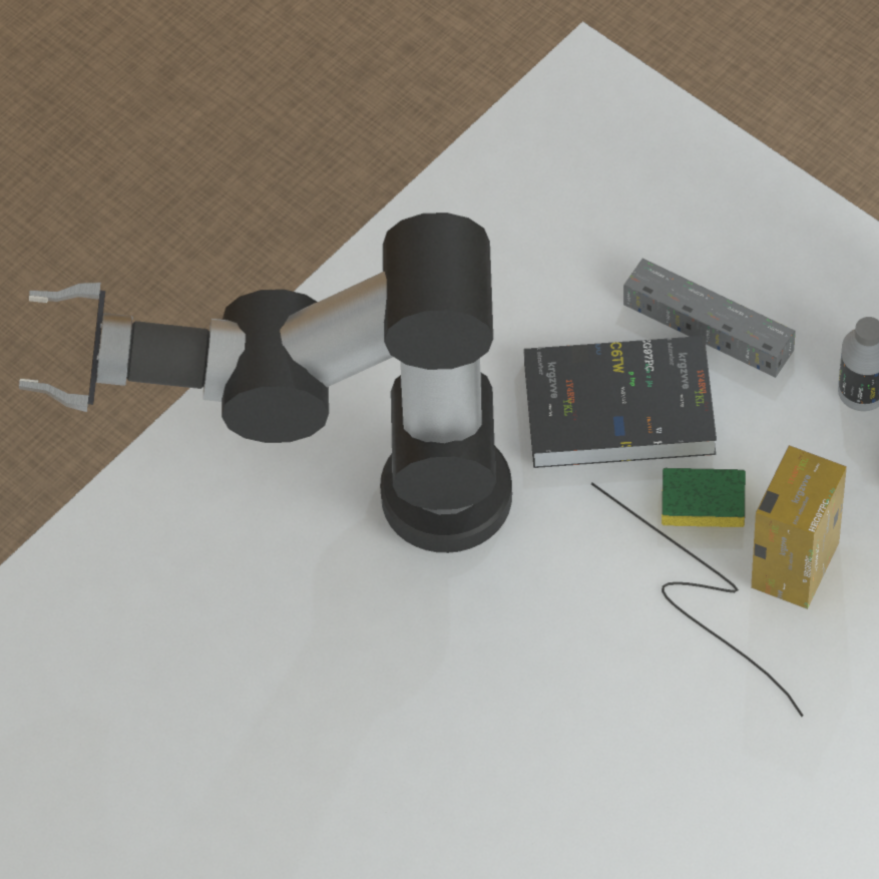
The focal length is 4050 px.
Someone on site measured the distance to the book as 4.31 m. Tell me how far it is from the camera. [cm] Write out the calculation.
Distance = 431.0 cm (from the question)
So the depth is 431.0 cm.
